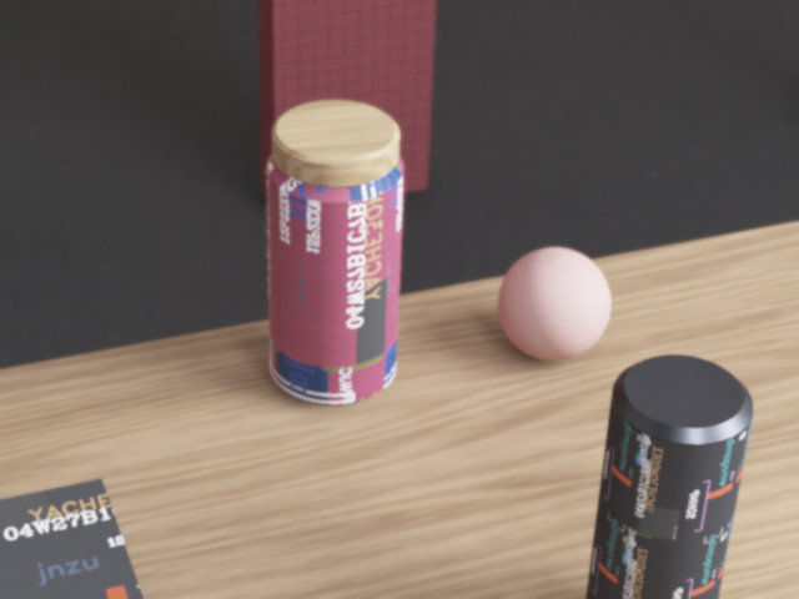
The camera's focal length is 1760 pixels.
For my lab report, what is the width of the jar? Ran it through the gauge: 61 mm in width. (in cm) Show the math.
Physical span = 6.1 cm (from the question)
So the width is 6.1 cm.
